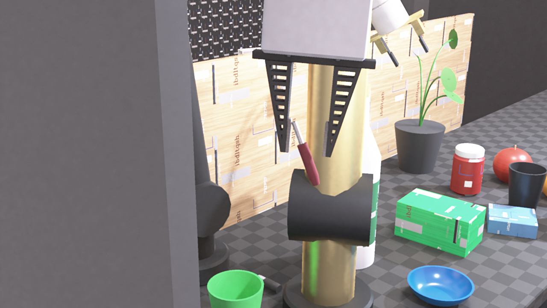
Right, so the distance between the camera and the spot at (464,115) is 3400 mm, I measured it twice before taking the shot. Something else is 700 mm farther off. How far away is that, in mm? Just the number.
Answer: 4100
